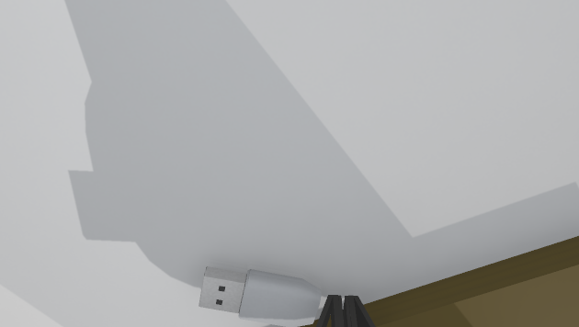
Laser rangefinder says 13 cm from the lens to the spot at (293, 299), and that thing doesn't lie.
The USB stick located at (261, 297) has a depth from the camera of 13 cm.
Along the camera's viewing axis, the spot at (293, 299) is 13 cm out.
